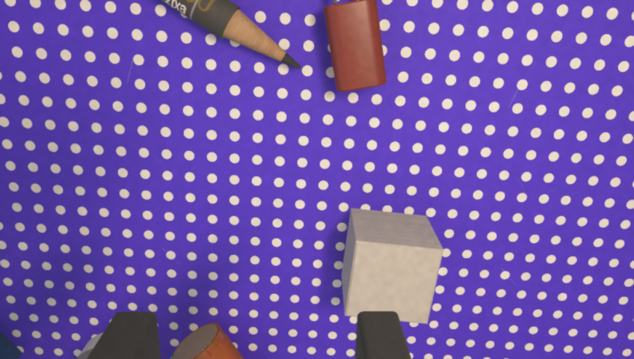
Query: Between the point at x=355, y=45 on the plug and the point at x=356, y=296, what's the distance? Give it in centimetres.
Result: My estimate is 12.1 centimetres.
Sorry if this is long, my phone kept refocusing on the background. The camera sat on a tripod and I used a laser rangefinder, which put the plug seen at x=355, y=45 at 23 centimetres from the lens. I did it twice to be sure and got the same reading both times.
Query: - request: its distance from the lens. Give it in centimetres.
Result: According to the information above, 23 centimetres.
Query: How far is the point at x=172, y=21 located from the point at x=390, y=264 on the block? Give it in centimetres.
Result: It comes to 17 centimetres.
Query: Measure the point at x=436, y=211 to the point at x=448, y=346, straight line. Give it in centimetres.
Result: It comes to 9.8 centimetres.
